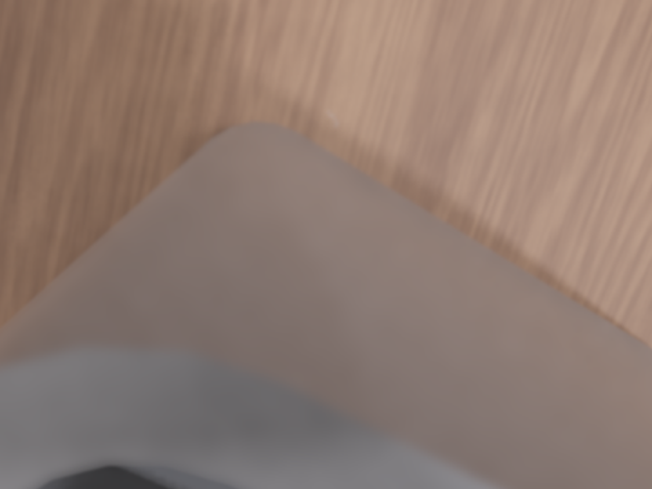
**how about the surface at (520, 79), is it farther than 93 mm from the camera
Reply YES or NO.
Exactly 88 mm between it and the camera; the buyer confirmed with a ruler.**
NO

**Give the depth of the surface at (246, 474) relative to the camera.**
approx. 22 mm

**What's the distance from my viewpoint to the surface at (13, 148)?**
approx. 89 mm

